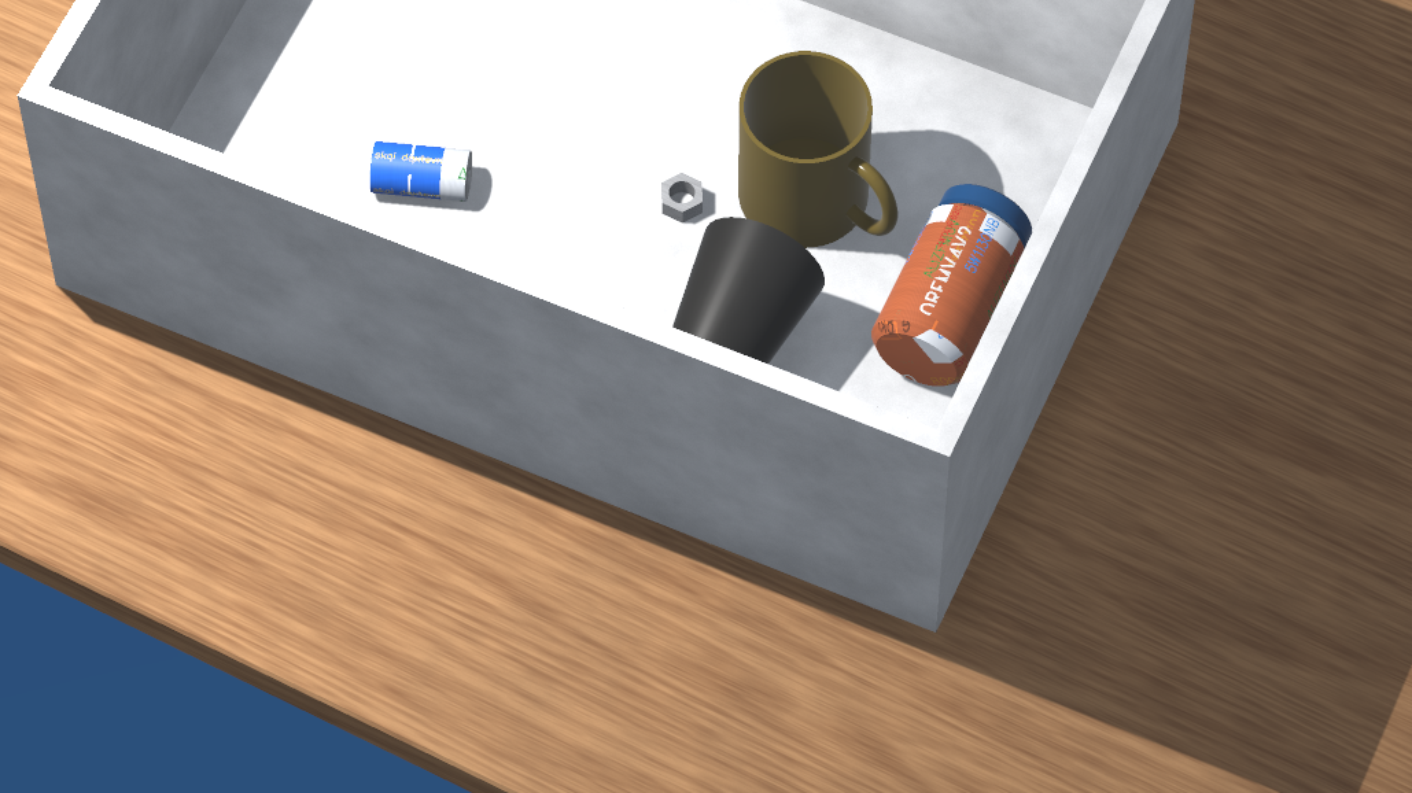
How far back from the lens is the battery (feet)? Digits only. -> 11.1
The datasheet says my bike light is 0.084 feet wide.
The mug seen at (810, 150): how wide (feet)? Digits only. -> 0.3
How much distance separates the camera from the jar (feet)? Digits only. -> 10.8
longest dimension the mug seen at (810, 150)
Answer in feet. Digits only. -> 0.4
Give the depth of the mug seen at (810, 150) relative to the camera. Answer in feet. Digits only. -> 11.2
